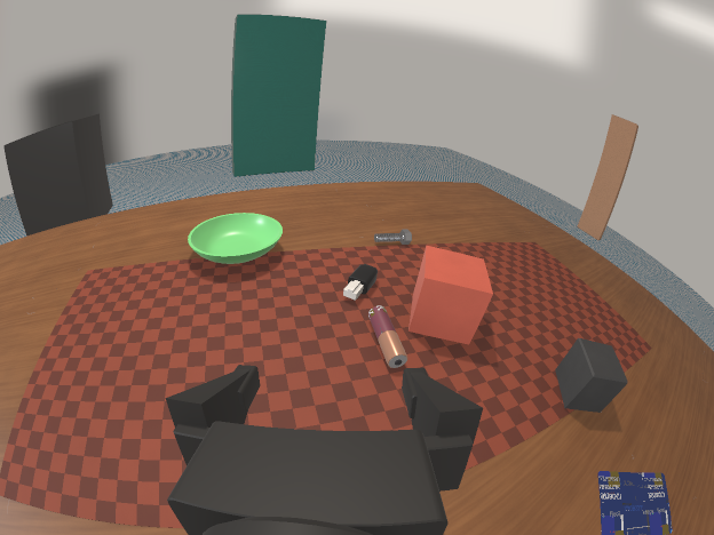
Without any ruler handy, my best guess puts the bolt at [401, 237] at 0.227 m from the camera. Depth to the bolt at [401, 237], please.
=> In camera coordinates, the bolt at [401, 237] has a depth of 0.345 m.
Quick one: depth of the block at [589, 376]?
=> The range from the camera to the block at [589, 376] is 0.154 m.
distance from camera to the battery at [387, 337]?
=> Along the camera's viewing axis, the battery at [387, 337] is 0.202 m out.
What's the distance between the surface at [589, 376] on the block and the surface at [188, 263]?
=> In the real scene, the surface at [589, 376] on the block and the surface at [188, 263] are separated by 0.355 m, point to point.
